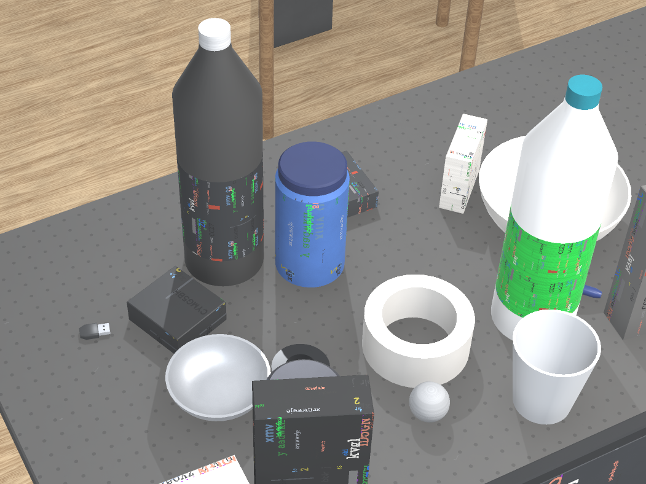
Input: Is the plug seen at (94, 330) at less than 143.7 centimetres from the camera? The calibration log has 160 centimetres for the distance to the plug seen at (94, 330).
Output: no
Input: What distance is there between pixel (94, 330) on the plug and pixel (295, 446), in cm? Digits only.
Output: 42.4
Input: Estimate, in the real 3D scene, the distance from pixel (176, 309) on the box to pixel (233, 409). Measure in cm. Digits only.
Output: 15.8
